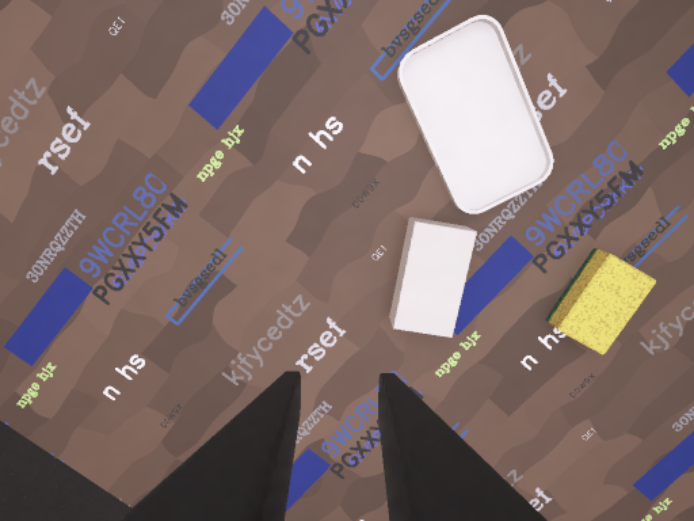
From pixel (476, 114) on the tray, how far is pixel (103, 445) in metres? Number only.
0.525
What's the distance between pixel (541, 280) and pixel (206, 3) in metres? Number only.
0.417
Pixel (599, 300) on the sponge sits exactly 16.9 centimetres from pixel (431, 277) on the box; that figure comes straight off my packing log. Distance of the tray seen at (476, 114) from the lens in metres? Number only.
0.432
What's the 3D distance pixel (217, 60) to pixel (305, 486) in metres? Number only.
0.458
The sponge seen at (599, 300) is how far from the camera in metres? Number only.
0.447
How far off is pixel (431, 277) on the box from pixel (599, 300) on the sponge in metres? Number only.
0.169
